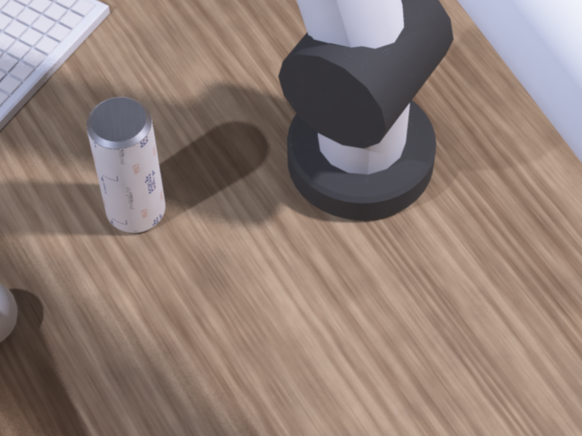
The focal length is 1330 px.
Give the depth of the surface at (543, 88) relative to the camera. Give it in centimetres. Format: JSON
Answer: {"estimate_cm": 75.4}
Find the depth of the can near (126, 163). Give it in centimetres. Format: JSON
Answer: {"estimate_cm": 107.9}
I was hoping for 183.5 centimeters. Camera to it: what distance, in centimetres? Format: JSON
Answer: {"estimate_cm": 107.9}
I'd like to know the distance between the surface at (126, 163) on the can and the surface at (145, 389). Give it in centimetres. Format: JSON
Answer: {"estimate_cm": 18.6}
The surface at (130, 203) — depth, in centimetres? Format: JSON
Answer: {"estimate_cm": 112.6}
